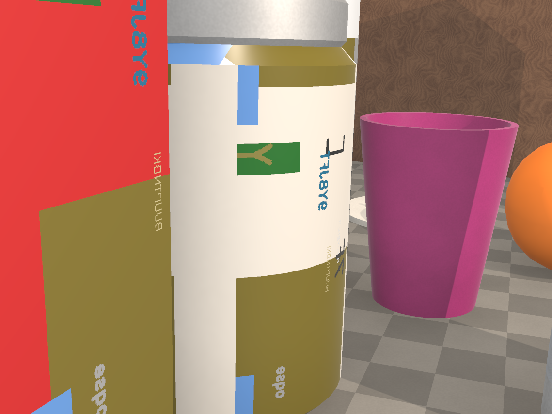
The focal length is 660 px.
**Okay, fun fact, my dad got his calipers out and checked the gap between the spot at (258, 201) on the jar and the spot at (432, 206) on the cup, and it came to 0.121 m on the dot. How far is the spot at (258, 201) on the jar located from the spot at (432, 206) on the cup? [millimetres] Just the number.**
121

